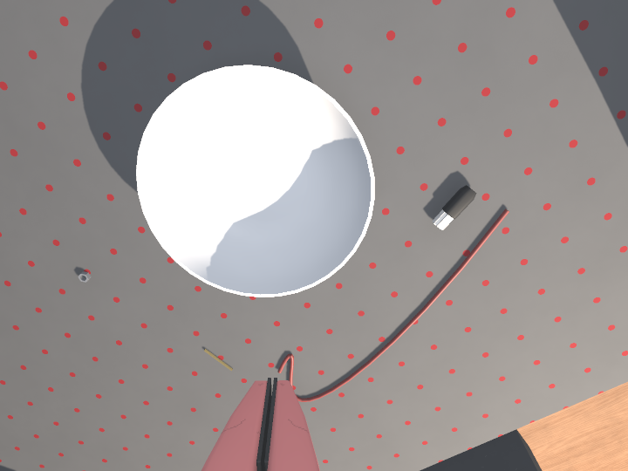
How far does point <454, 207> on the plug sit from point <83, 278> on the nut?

38.5 centimetres.

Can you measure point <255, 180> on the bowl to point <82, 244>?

19.8 centimetres.

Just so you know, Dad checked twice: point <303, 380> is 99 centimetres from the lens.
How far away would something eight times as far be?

792 centimetres.

